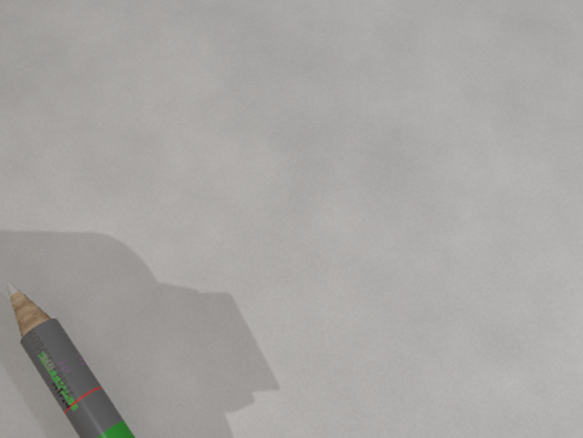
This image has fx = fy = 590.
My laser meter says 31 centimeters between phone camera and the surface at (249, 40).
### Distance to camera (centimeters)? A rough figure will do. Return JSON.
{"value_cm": 31}

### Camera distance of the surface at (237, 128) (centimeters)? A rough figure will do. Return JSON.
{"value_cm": 29}

